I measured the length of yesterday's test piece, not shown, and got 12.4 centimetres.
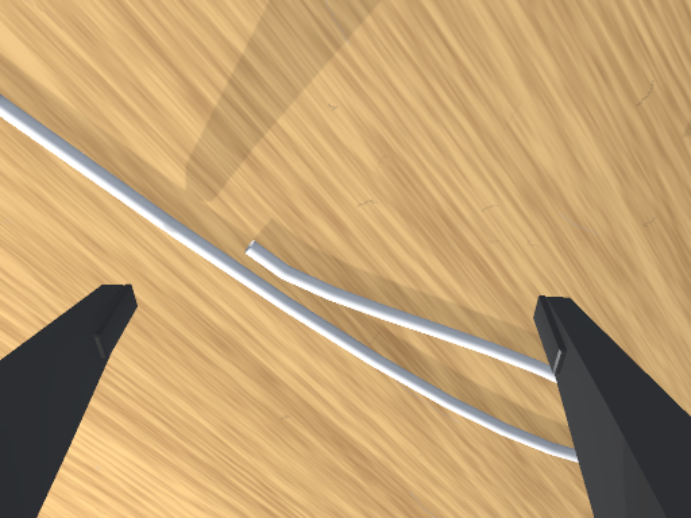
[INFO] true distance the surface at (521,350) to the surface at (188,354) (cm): 11.2
